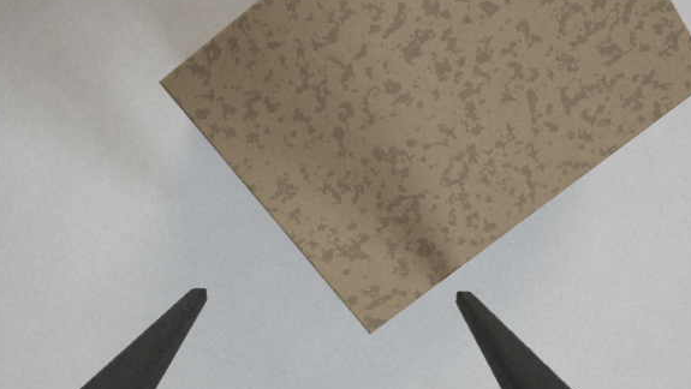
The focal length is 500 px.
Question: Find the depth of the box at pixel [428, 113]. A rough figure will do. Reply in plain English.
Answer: Approximately 12 cm.

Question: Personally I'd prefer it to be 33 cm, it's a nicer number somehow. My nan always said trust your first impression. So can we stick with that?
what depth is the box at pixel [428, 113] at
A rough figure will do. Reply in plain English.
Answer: The depth is 12 cm.

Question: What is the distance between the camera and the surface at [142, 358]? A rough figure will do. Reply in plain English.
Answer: It's about 9 cm away.

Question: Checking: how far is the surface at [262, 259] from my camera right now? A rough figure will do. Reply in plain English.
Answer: It's 17 cm away.

